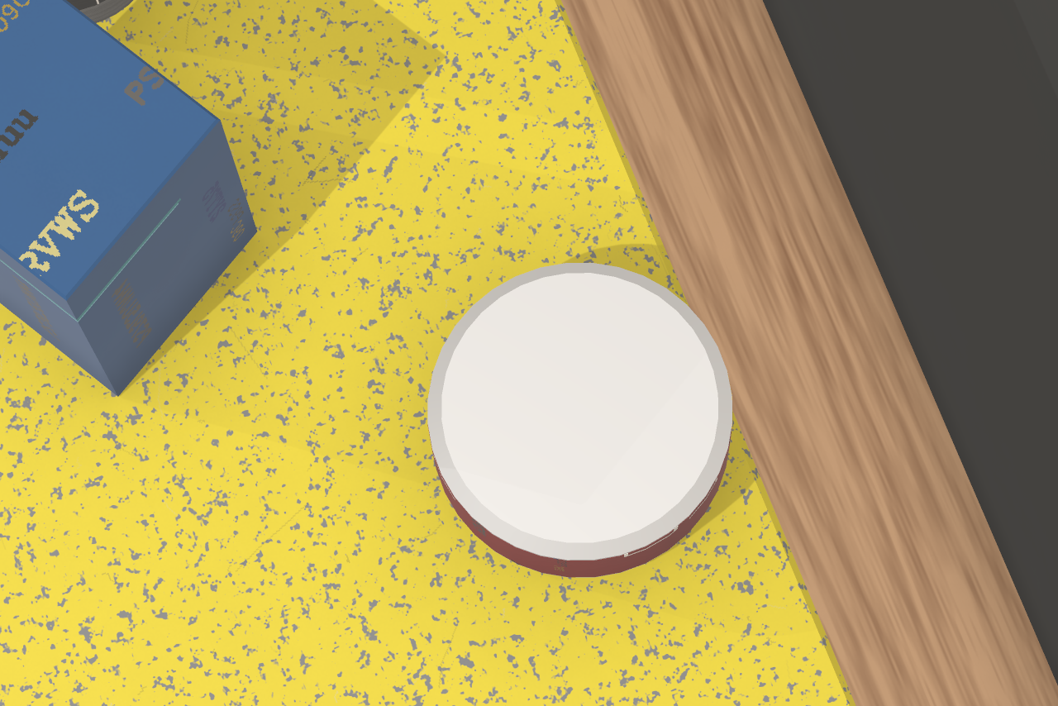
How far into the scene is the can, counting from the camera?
Close to 112.1 cm.
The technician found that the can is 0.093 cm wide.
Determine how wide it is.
About 8.4 cm, going by the photo. Is 0.093 cm a typo?
